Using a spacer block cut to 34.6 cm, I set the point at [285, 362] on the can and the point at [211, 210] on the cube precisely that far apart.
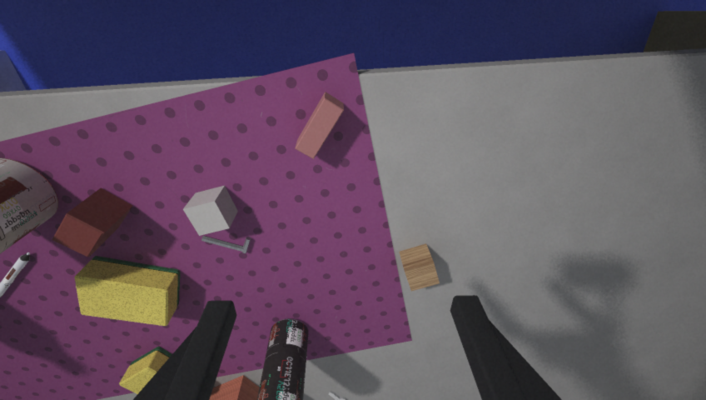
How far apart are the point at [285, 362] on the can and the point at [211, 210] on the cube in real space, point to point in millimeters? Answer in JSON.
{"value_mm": 346}
